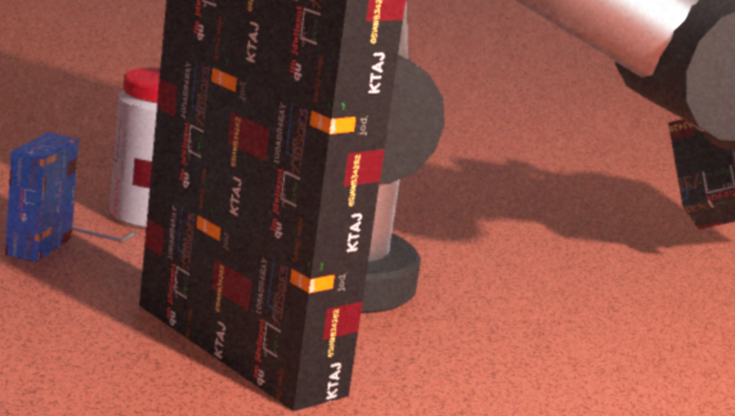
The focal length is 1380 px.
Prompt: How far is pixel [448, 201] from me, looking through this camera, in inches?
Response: 56.4

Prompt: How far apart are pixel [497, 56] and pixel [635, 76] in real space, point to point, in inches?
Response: 43.6

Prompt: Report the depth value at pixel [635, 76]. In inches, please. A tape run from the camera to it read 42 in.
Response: 42

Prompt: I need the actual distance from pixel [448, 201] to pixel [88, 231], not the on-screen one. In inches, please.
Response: 15.6

